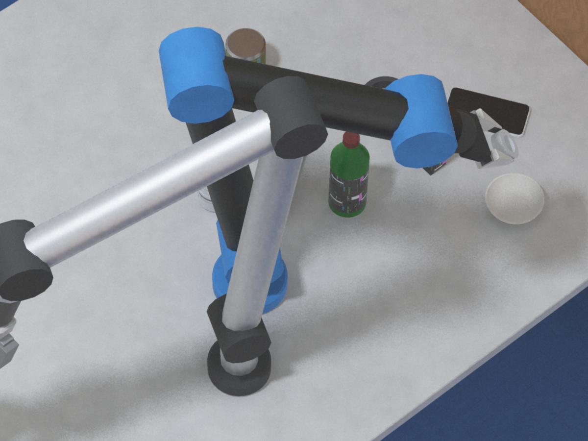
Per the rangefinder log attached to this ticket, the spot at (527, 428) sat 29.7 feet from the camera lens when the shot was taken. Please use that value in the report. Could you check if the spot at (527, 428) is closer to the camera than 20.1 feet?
No.
